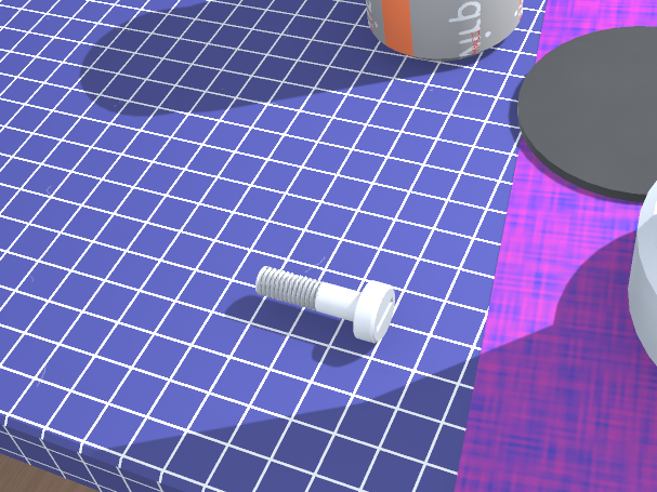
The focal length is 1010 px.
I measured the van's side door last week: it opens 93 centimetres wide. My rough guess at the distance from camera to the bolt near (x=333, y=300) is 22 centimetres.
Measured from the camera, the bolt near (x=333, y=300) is 32 centimetres away.
